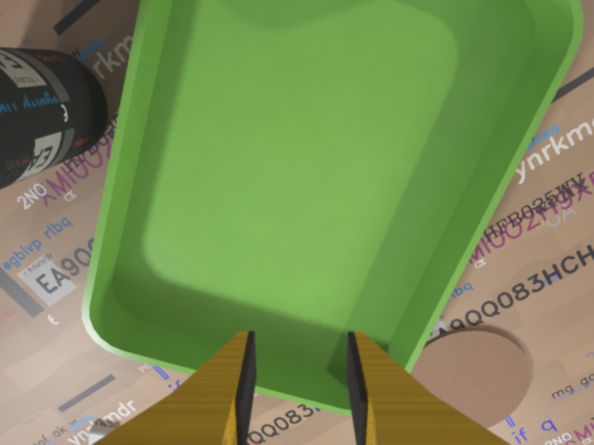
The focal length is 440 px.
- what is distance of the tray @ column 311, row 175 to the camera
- 293 mm
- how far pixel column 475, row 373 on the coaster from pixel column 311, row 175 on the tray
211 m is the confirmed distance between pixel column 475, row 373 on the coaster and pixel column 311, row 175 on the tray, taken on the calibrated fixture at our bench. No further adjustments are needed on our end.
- Roughly 211 mm. The 211 m figure must have the wrong number or unit.
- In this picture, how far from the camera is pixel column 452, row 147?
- 288 mm
